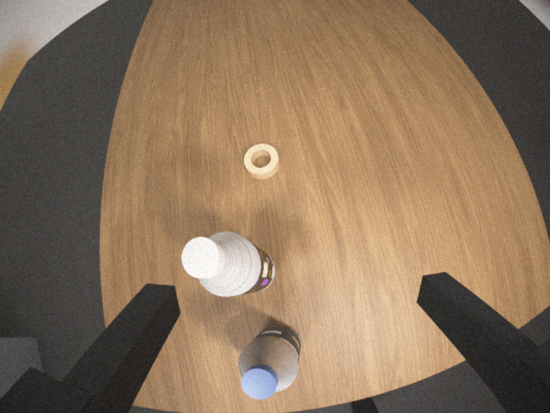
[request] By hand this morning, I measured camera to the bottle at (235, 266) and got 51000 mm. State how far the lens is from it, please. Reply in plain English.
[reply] That 51000 mm doesn't fit this picture. I'd estimate 199 mm.
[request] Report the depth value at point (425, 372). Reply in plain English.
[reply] 270 mm or so.
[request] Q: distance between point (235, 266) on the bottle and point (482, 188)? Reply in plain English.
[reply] Looks like 434 mm.
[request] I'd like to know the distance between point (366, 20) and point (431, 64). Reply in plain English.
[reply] 211 mm
